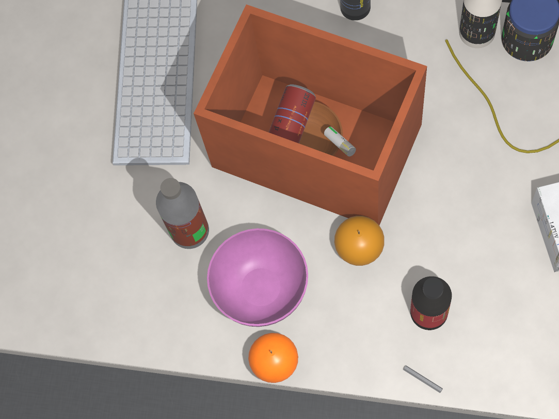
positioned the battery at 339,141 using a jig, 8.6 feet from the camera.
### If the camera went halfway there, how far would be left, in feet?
4.3 feet

